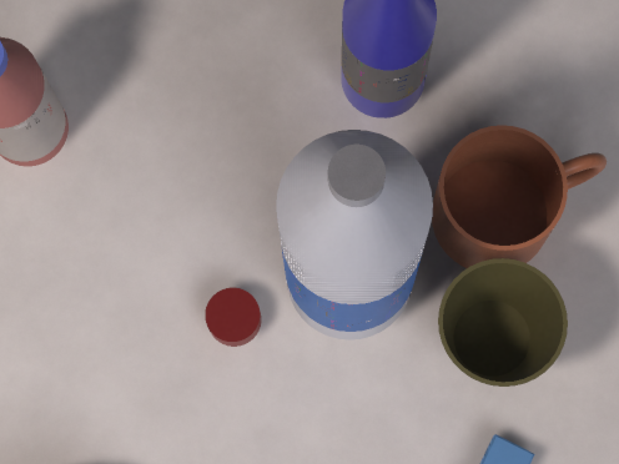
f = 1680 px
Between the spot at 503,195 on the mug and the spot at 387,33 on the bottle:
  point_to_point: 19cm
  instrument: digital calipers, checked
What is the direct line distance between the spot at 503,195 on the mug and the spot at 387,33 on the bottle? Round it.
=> 19cm.
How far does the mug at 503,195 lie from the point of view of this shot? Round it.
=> 116cm.
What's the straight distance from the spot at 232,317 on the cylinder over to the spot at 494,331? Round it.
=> 18cm.
